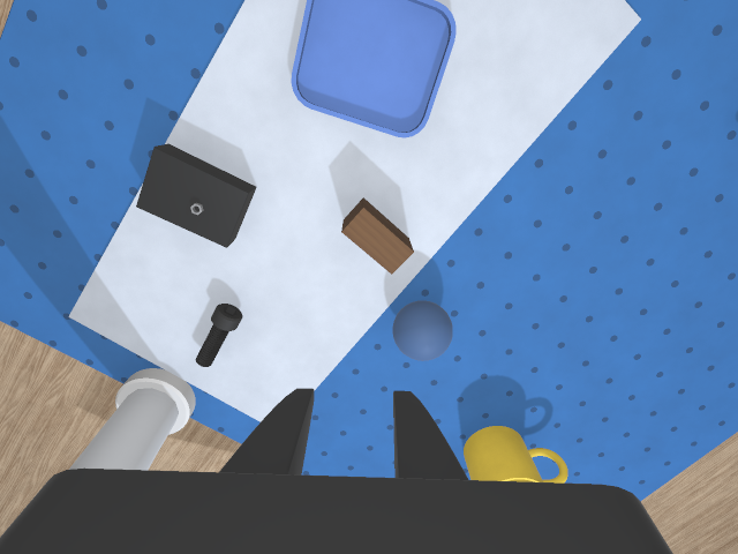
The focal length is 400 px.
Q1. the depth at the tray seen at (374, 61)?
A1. 37.3 cm

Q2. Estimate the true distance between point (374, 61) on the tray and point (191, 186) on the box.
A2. 20.7 cm

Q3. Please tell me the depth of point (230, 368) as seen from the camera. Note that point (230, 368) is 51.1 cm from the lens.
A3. 51.1 cm

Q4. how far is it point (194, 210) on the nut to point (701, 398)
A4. 67.8 cm

